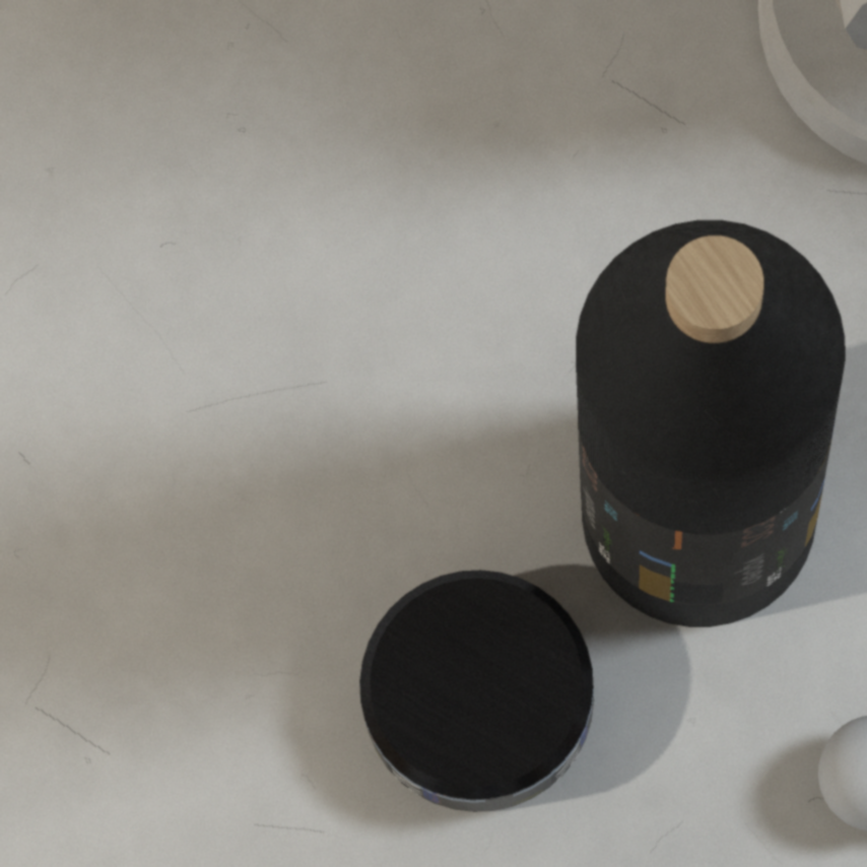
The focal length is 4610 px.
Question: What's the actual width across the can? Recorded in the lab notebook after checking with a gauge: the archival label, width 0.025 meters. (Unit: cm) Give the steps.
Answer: Distance from the camera ~ 167.0 cm
Opposite edges: (360, 699), (593, 682)
Size in the image = sqrt((593 - 360)**2 + (699 - 682)**2) = 234 px
Physical size = distance from the camera * size in the image / focal length = 167.0 * 234 / 4610 = 8.5 cm
